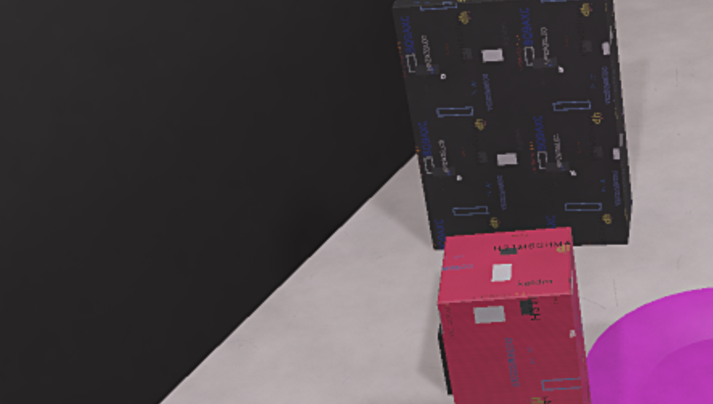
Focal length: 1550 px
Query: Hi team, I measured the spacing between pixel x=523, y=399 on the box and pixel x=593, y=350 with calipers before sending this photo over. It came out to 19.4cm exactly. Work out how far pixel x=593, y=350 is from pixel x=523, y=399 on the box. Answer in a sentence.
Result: The vector from pixel x=523, y=399 on the box to pixel x=593, y=350 has a length of 19.4cm.
